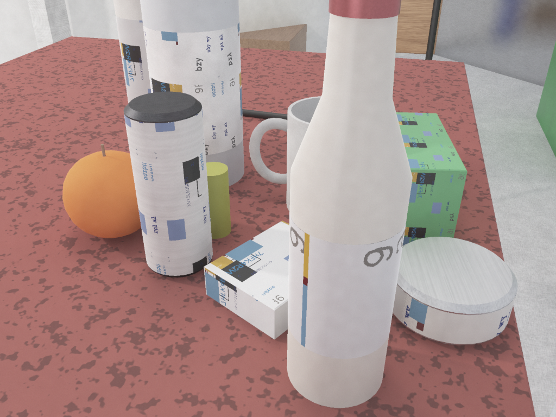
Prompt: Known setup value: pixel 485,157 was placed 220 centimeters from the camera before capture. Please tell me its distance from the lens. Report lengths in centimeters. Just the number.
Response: 220

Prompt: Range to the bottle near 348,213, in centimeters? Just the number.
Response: 20

